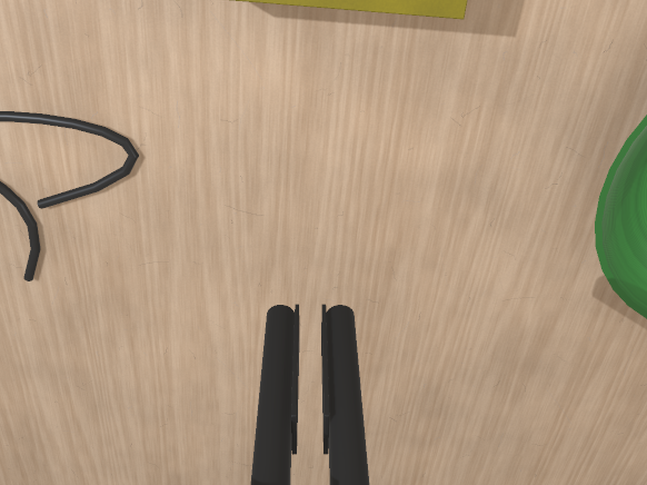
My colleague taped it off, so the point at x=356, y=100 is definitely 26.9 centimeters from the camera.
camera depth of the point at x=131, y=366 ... 36.4 centimeters.
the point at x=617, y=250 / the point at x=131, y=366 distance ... 27.3 centimeters.
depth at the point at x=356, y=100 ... 26.9 centimeters.
